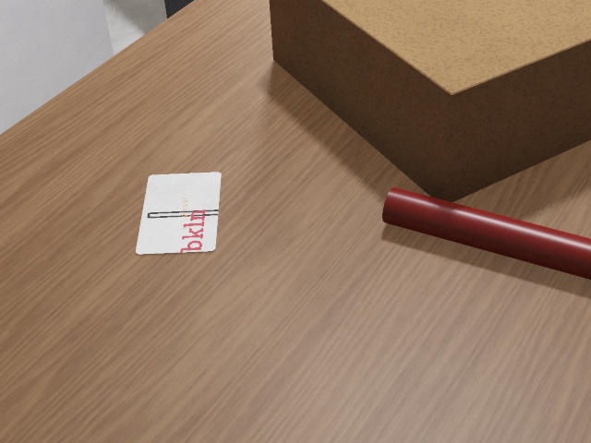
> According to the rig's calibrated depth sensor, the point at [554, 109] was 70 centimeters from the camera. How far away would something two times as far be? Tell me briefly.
It works out to 140 centimeters.
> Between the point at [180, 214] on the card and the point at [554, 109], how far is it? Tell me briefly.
Straight line: 30 centimeters.
